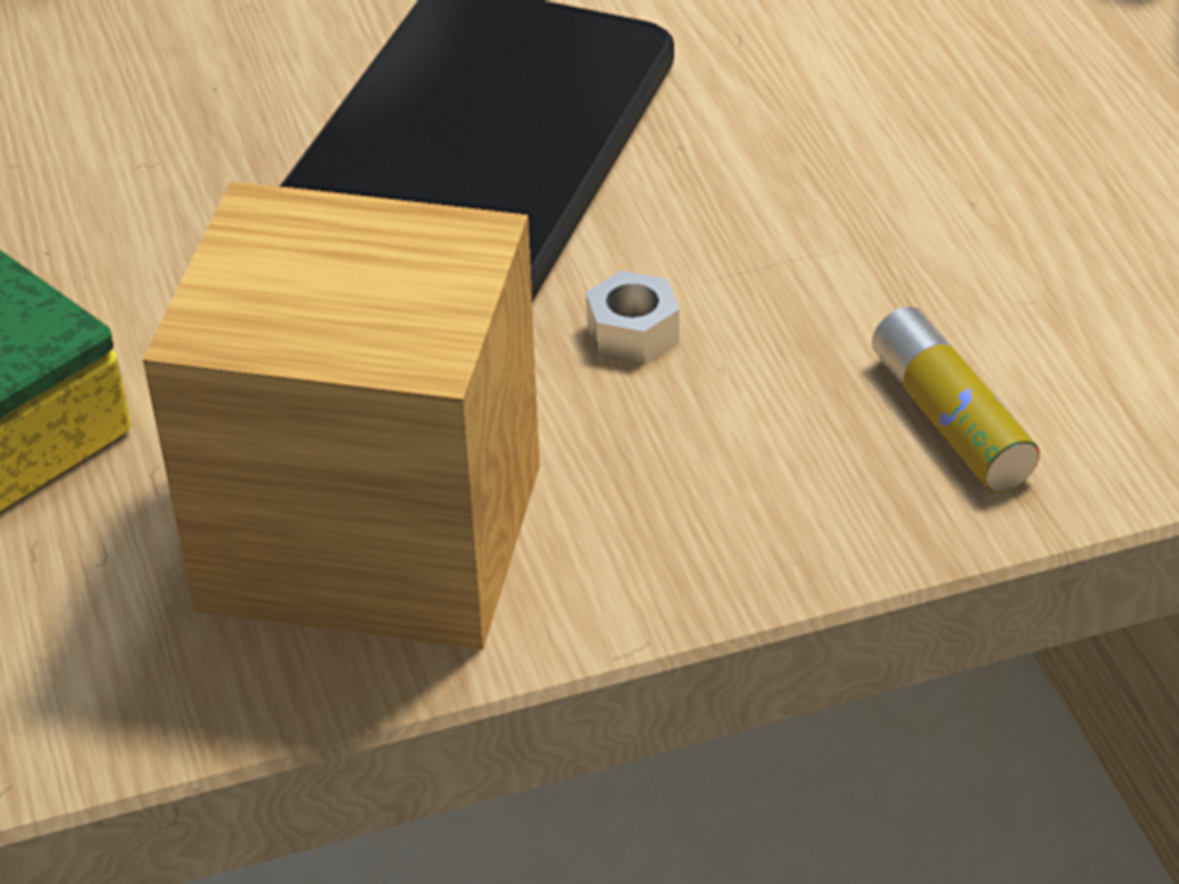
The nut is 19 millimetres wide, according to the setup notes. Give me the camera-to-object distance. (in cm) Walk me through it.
Physical size ≈ 1.9 cm, as given
Edge pixels: (587, 317), (678, 317)
Apparent size = 678 - 587 = 91 px
Focal length ≈ 2420 px
Depth = focal length * physical size / apparent size = 2420 * 1.9 / 91 = 50.5 cm
